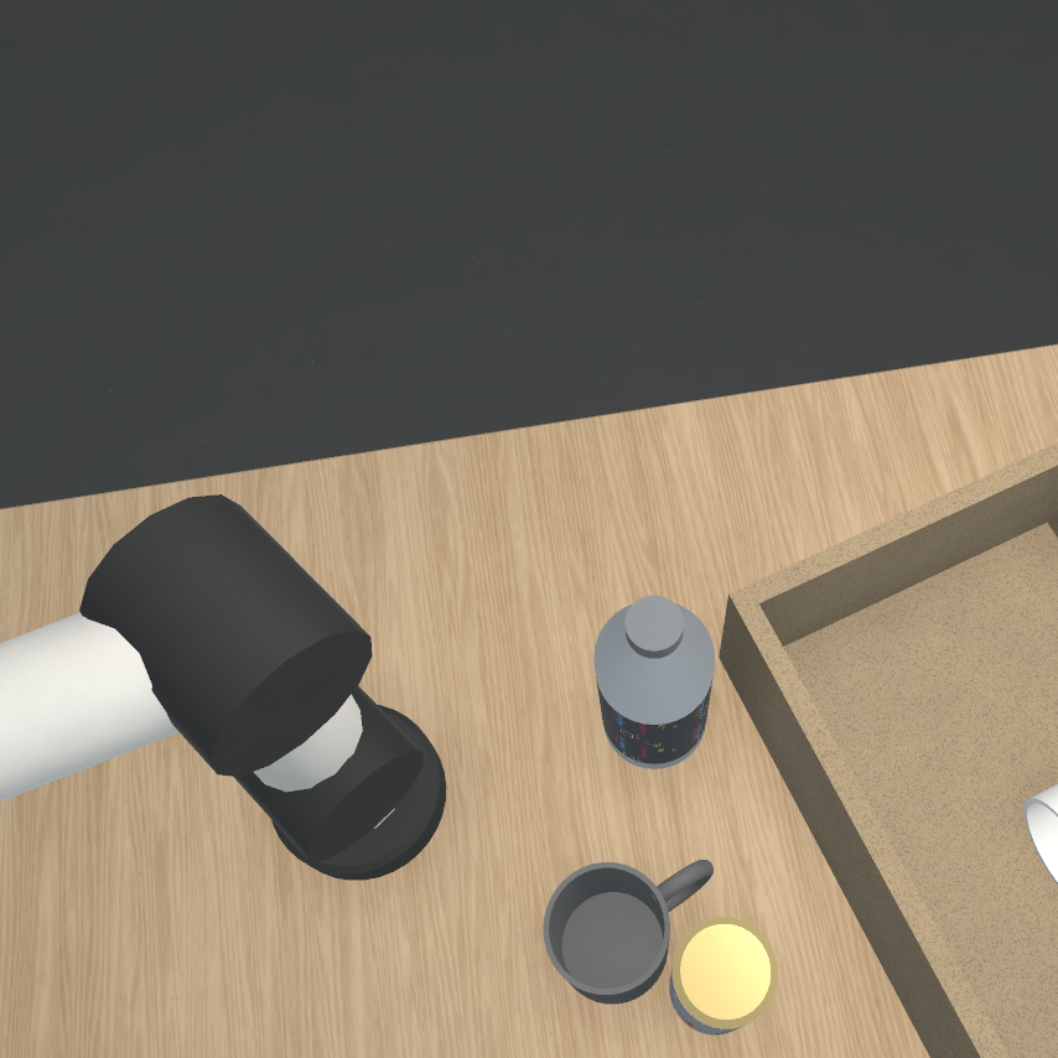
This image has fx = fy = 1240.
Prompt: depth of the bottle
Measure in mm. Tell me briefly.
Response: Close to 654 mm.

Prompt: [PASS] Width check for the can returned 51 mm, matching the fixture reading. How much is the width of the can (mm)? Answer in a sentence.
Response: The answer is 51 mm.

